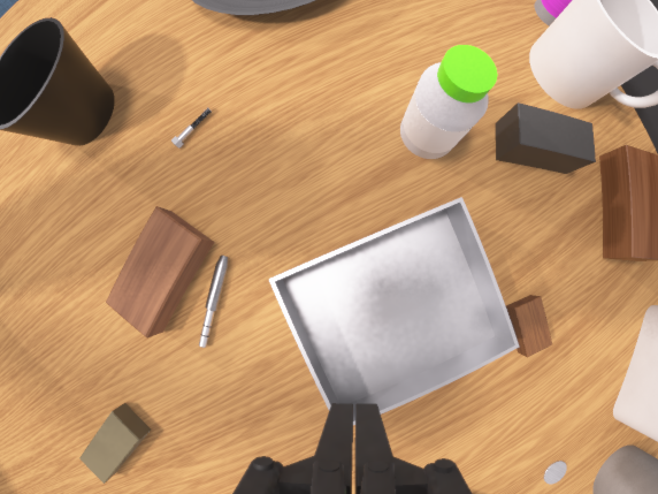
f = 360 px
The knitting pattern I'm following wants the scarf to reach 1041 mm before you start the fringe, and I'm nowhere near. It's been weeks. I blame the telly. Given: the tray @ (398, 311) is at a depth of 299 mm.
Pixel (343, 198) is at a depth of 309 mm.
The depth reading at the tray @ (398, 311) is 299 mm.
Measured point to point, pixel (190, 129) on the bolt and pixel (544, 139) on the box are 311 mm apart.
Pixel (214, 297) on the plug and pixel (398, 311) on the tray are 157 mm apart.
